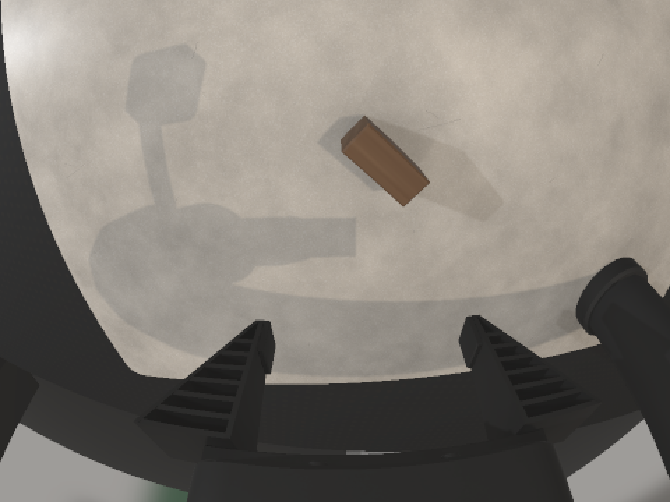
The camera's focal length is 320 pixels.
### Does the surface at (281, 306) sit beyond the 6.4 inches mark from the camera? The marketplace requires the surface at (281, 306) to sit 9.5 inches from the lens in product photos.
Yep.

